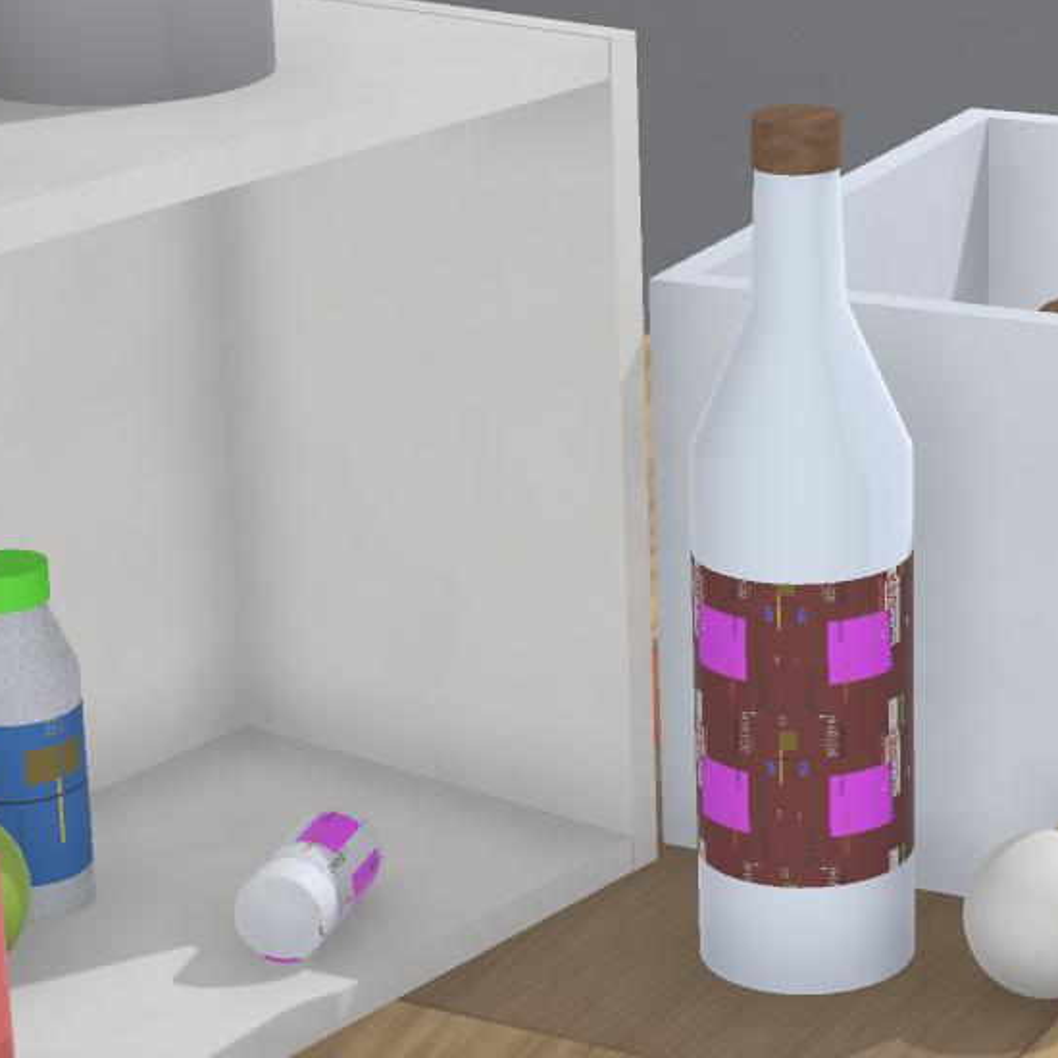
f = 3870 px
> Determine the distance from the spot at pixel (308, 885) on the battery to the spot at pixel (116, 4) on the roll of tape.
1ft or so.
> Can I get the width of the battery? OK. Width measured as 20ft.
I think there's been a mix-up: it looks like 0.1ft, not 20ft.
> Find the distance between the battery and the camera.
It's 4.3ft away.
